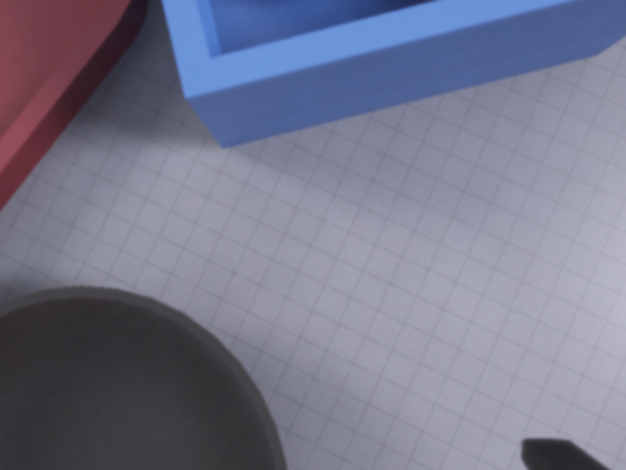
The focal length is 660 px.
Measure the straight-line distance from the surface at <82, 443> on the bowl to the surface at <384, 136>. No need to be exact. 5 inches
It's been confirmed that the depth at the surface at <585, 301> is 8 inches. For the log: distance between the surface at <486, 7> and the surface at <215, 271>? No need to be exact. 4 inches
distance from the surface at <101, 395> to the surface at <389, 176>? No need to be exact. 4 inches
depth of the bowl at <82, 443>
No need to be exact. 8 inches
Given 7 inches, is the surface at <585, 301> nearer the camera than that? no
